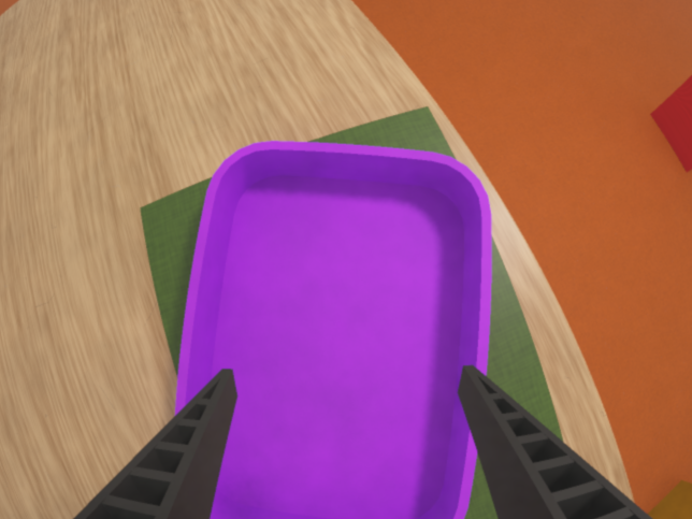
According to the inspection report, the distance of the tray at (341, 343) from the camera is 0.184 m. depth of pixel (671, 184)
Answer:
approximately 0.74 m
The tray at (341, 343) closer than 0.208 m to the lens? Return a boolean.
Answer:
true
